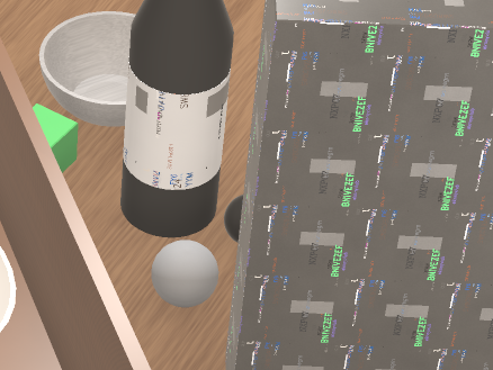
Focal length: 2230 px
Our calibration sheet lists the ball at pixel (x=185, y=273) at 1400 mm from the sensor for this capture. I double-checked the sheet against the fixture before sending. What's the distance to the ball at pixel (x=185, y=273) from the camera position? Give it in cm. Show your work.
Depth = 140.0 cm, as given
Answer: 140.0 cm
